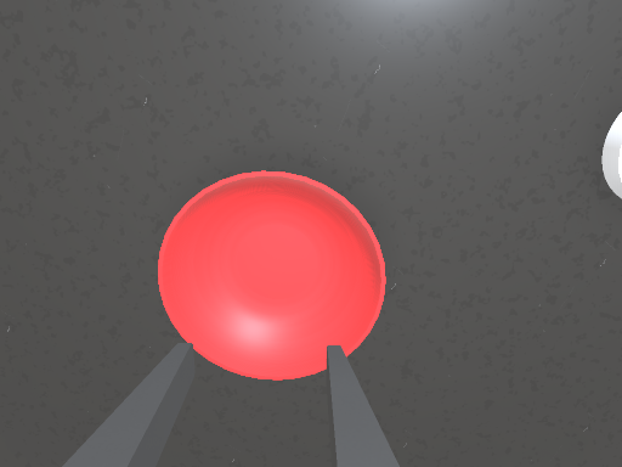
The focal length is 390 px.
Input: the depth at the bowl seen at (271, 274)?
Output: About 32 cm
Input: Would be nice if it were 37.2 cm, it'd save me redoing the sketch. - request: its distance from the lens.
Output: About 32 cm
